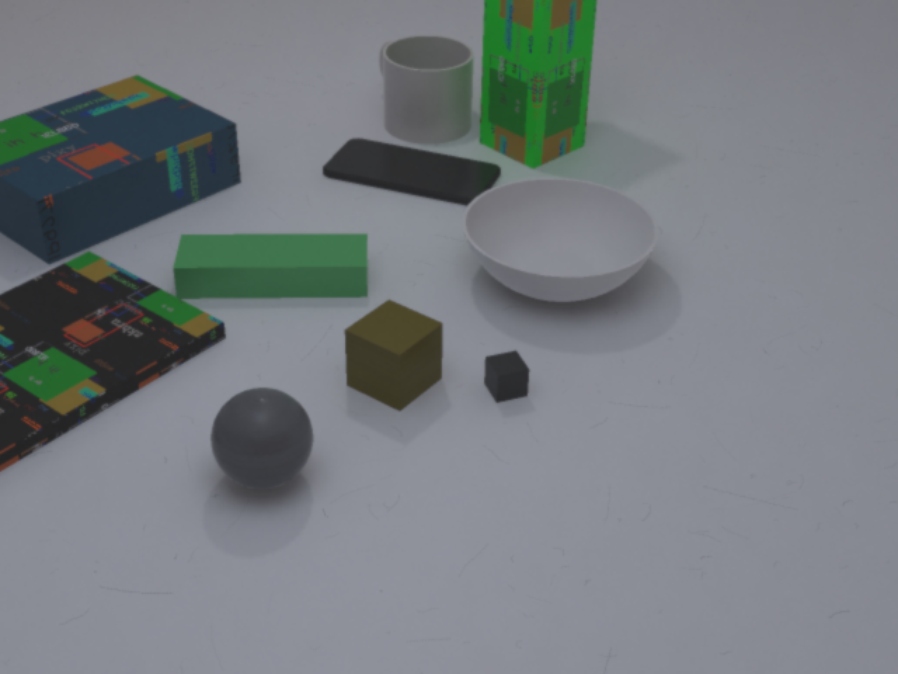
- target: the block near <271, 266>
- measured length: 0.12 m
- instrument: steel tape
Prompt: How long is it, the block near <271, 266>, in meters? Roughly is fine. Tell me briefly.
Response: 0.12 m.

